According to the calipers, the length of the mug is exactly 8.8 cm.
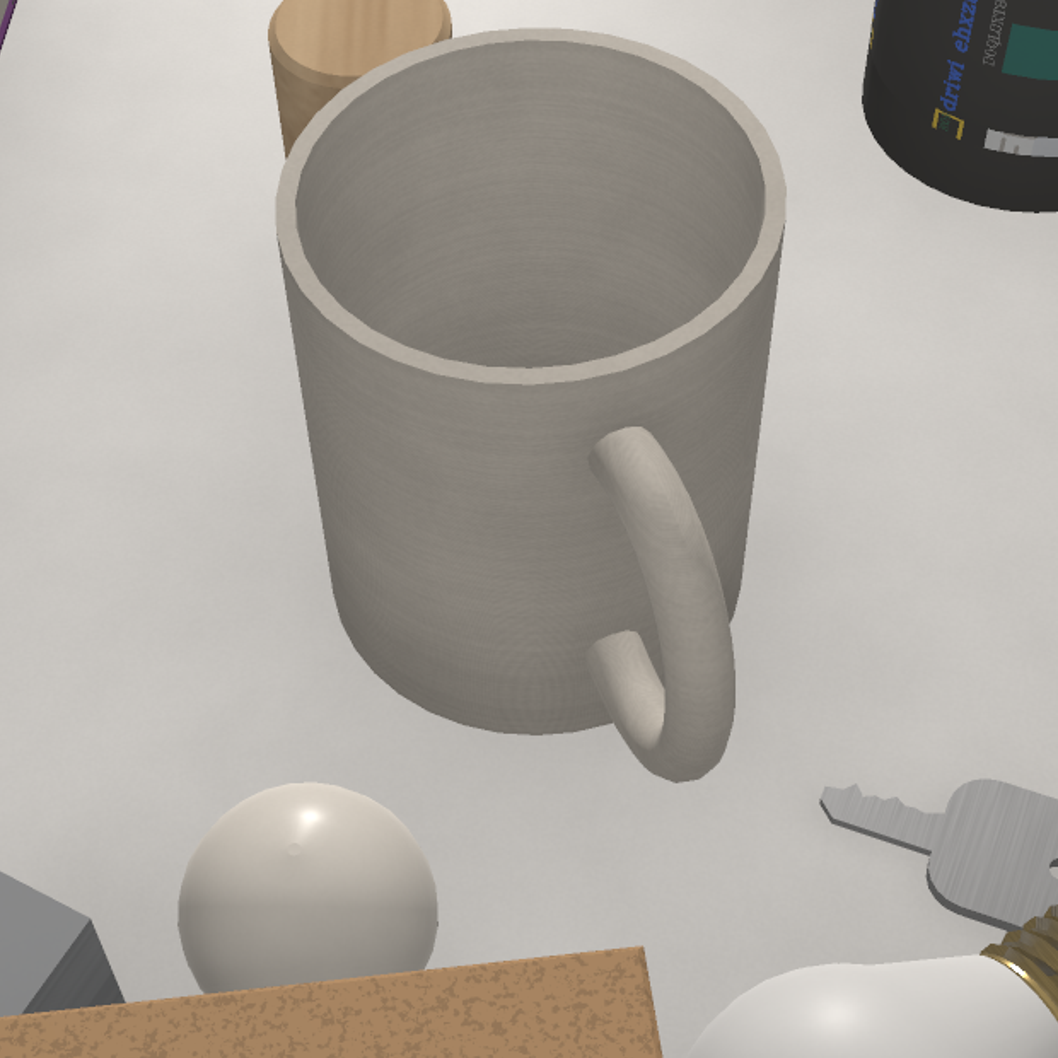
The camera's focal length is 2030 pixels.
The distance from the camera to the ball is 22.3 cm.
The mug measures 5.5 cm across.
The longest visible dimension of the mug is 8.8 cm.
